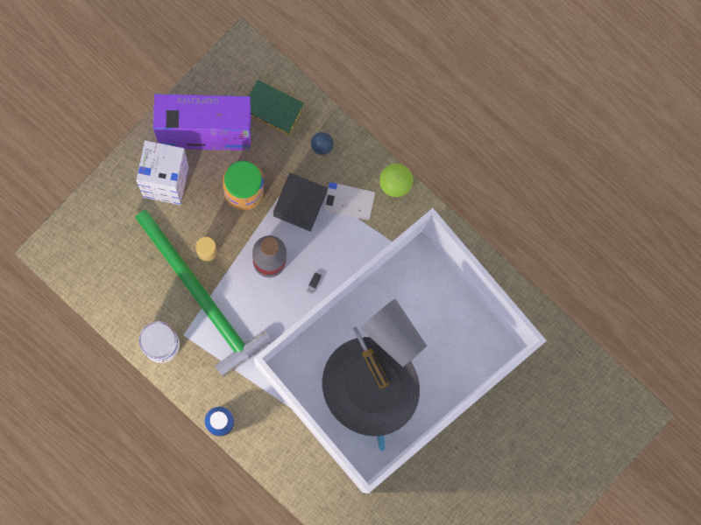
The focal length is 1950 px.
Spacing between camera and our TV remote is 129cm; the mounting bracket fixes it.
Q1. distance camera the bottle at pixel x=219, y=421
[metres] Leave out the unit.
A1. 3.41

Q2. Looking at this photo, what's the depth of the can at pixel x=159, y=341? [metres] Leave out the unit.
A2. 3.41

